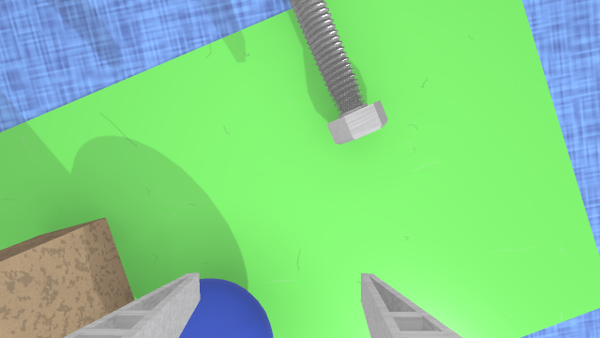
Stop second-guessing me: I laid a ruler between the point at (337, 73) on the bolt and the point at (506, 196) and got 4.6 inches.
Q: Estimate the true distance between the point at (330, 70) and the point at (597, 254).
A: It comes to 7.2 inches.
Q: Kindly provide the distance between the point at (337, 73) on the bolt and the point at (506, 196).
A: It's 4.6 inches, as stated.
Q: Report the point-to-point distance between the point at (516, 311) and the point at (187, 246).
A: It comes to 7.6 inches.
